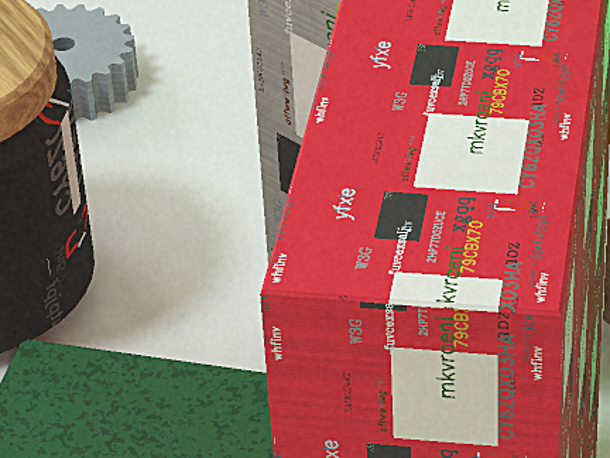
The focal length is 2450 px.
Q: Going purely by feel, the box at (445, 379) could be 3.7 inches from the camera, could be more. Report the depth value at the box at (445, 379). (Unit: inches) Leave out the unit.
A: 19.6
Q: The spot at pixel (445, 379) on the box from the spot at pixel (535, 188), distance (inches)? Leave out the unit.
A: 1.8
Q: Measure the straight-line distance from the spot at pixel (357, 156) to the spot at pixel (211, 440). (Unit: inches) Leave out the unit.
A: 8.1
